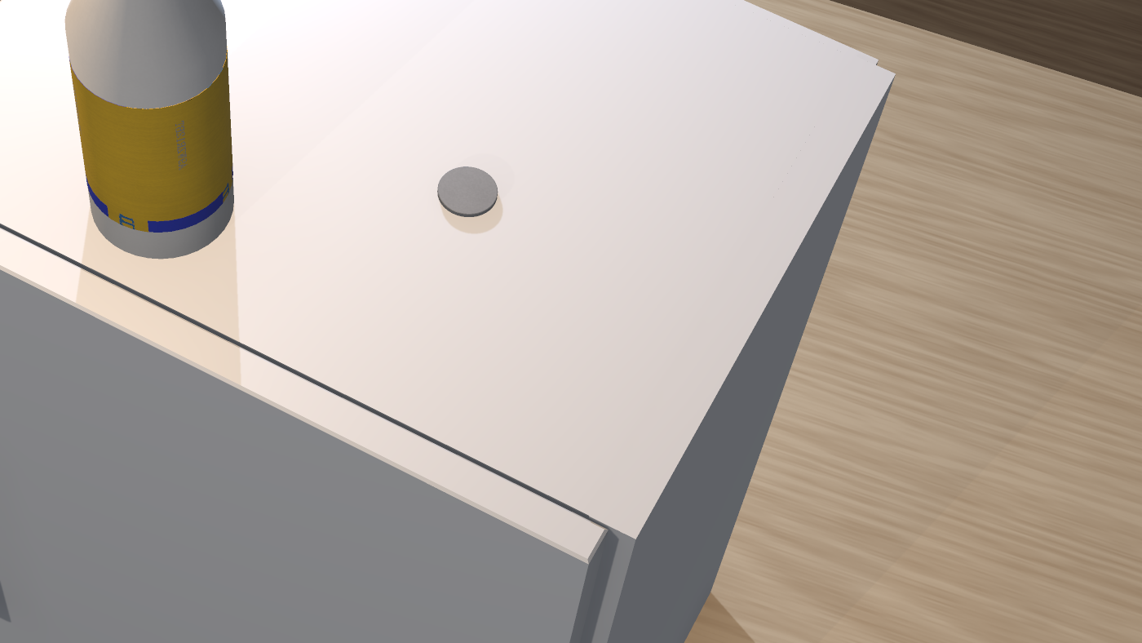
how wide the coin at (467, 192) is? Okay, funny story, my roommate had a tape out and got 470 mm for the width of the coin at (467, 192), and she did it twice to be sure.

It looks closer to 21 mm, so I'd double-check that 470 mm.

